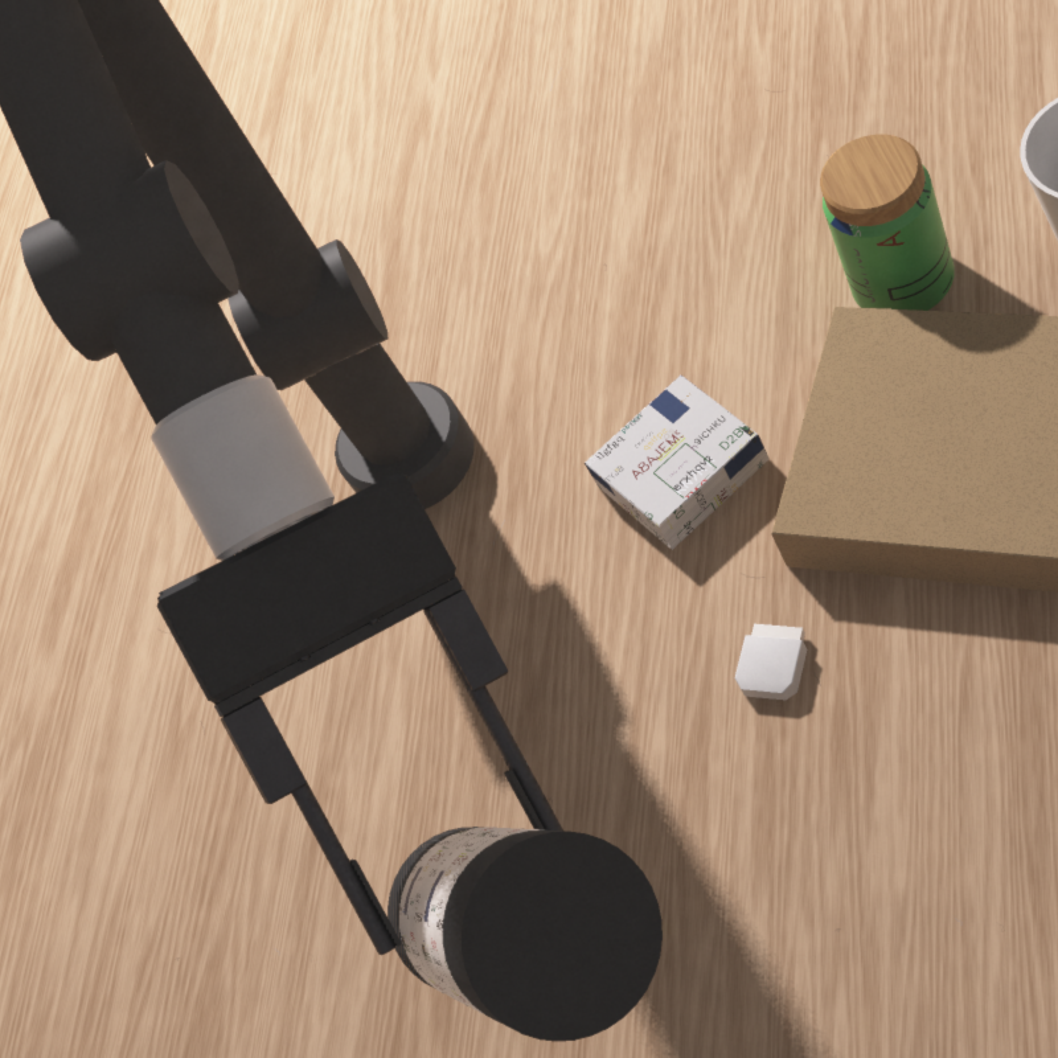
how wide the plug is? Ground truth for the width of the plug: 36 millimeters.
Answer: The answer is 36 millimeters.
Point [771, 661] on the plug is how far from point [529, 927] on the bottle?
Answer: I get 394 millimeters.
